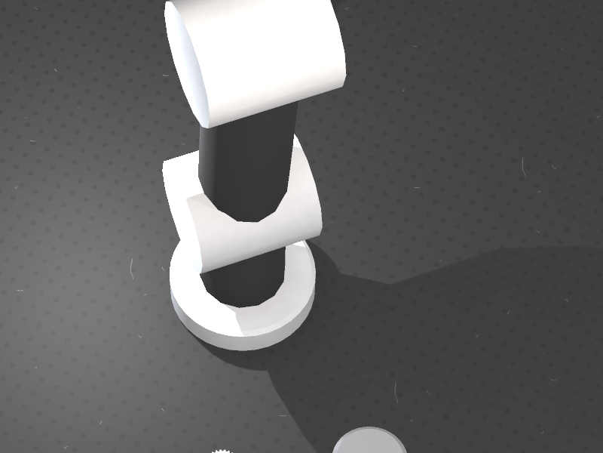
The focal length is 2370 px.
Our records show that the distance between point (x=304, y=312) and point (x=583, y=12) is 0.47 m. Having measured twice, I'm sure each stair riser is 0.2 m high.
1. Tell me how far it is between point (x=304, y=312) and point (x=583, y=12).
0.47 m
